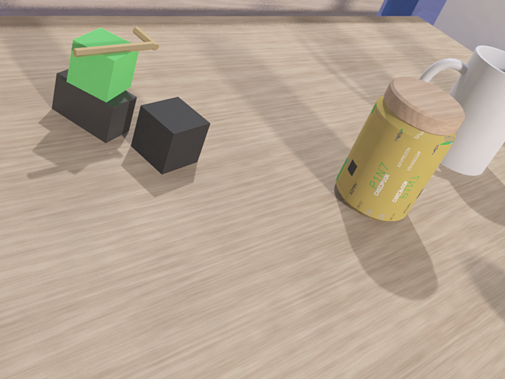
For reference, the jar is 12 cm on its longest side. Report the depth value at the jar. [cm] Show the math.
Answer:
Real span ≈ 12.0 cm (from the question)
Endpoints: (365, 216), (434, 85)
Span in pixels = √((434 - 365)² + (216 - 85)²) = 148 px
Focal length ≈ 580 px
Distance from the camera = focal length · real span / span in pixels = 580 · 12.0 / 148 = 47.0 cm
